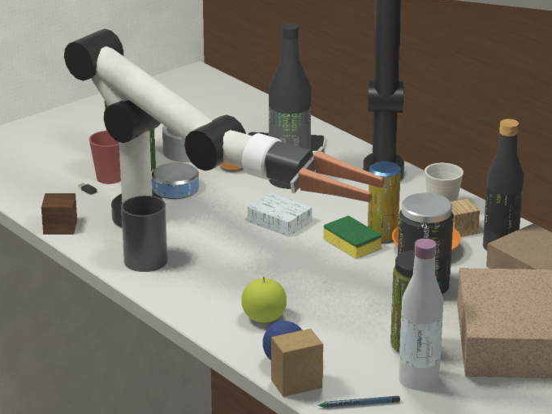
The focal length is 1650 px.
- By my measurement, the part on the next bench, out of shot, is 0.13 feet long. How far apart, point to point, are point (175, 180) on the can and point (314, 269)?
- approximately 1.2 feet
